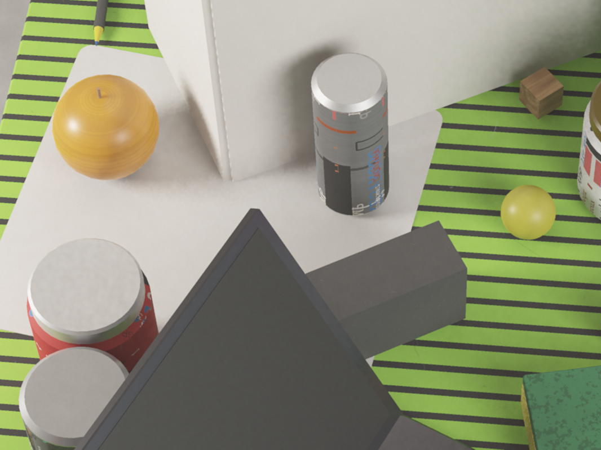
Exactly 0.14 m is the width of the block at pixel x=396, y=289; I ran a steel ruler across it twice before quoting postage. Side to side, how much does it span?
0.14 m
